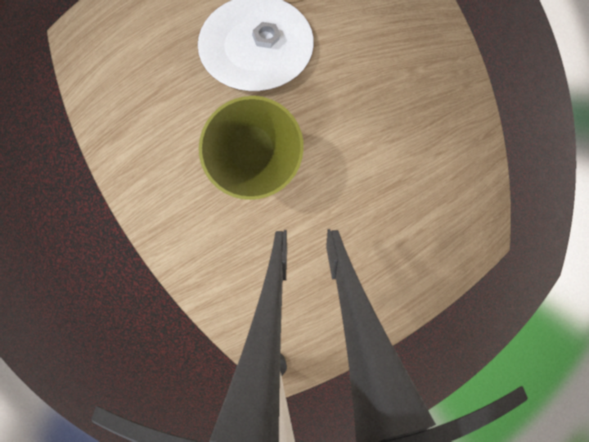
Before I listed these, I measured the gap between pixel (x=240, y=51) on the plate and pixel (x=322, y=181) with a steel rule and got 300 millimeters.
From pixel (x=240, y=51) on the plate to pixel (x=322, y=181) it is 300 millimeters.
